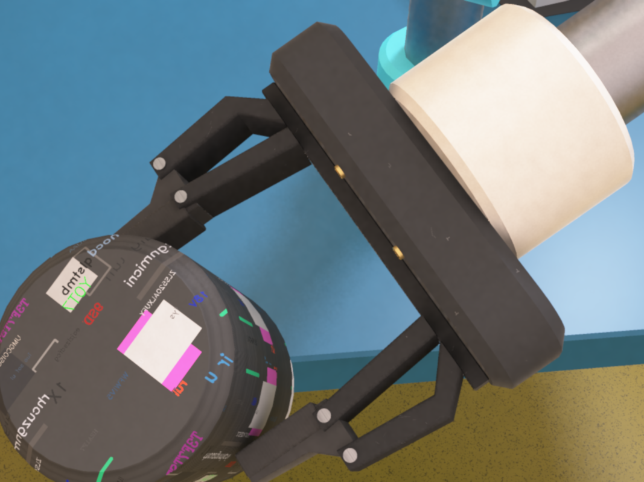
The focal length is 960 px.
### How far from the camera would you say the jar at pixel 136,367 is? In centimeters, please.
Approximately 27.9 cm

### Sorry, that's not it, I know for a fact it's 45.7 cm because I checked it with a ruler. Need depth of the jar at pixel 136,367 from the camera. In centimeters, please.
45.7 cm

